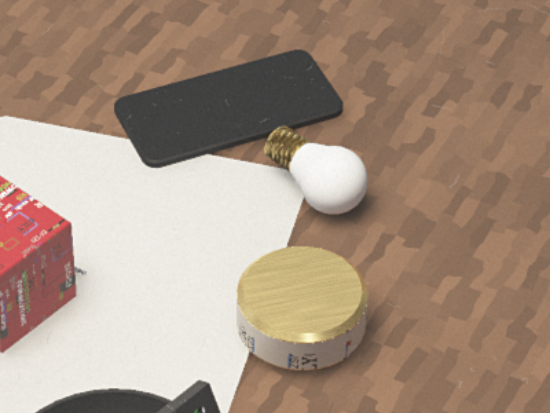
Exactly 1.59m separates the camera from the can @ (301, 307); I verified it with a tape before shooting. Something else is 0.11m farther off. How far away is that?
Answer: That would be 1.7m.
